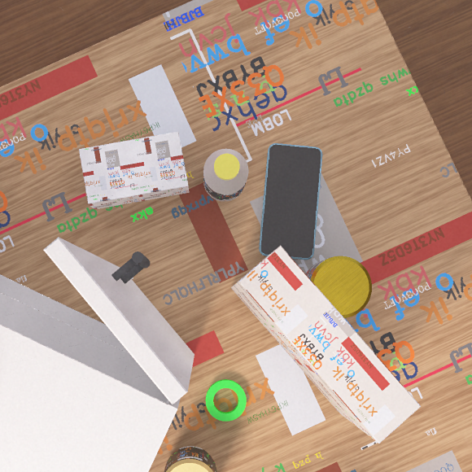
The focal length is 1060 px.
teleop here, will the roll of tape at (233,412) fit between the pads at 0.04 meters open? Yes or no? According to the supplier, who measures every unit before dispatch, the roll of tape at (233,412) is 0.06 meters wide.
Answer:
No
